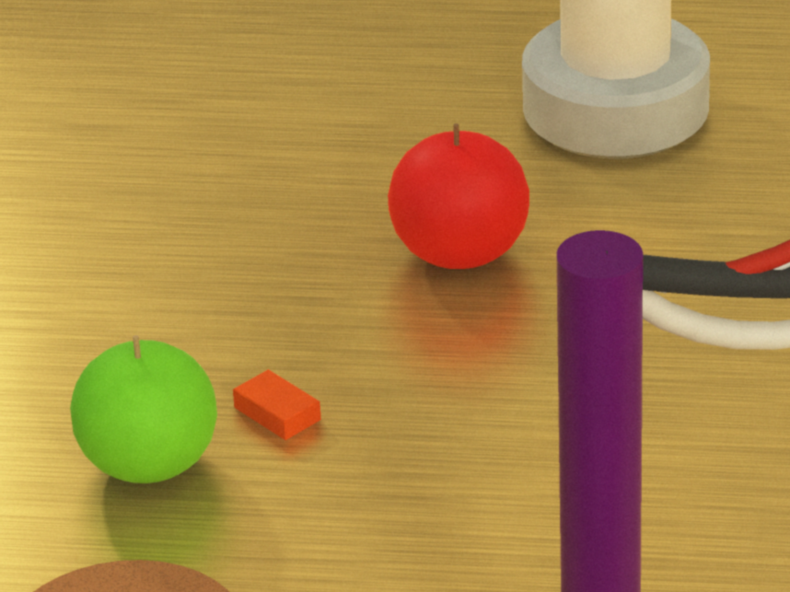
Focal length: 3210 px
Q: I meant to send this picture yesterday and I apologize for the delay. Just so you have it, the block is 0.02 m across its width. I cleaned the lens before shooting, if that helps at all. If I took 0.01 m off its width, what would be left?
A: 0.01 m.
